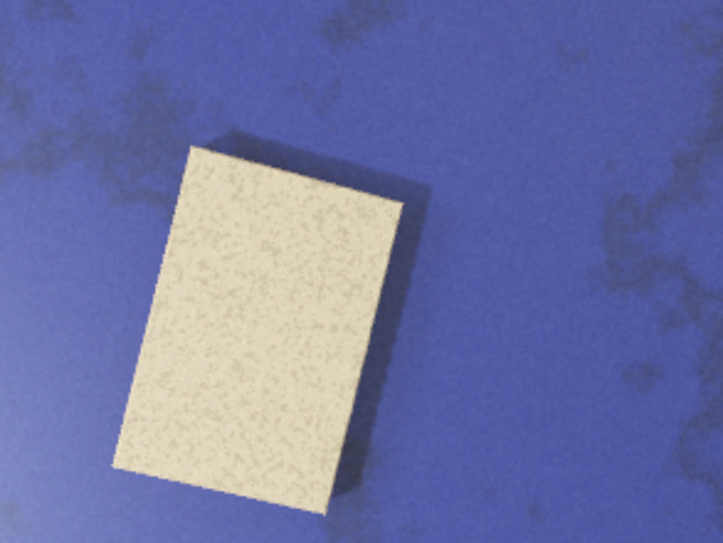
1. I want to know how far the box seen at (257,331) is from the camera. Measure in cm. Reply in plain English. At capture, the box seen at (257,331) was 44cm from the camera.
You said it's 44cm.
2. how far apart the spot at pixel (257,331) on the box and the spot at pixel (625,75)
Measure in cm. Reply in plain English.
I get 20cm.
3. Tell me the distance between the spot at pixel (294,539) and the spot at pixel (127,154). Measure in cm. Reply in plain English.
18cm
